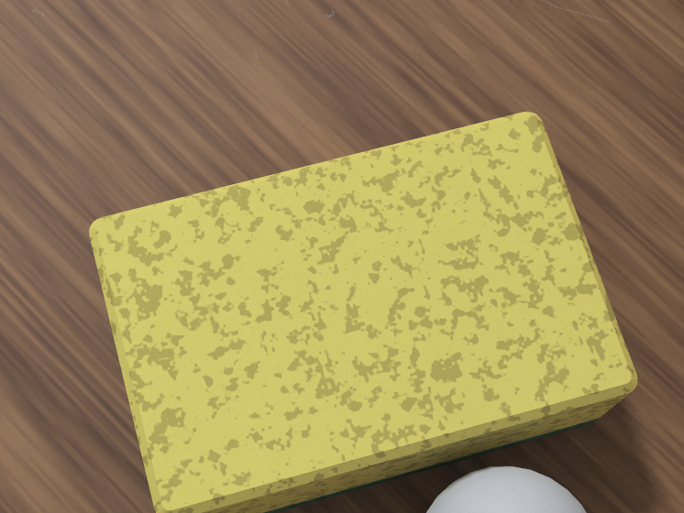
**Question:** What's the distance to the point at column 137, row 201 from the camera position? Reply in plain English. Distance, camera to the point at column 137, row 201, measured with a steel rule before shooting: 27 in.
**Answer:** It's 27 in, as stated.

